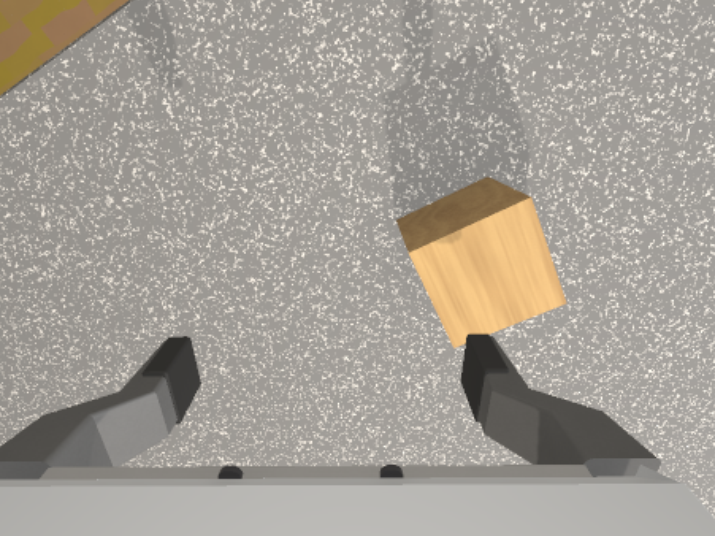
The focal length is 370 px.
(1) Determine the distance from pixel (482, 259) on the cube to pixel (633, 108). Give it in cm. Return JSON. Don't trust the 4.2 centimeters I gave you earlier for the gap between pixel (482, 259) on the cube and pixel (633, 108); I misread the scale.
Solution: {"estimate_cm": 11.6}
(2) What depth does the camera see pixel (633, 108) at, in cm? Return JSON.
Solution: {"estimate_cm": 18.7}
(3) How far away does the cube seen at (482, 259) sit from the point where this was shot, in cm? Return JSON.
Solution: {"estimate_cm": 16}
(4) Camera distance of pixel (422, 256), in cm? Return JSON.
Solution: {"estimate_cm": 16}
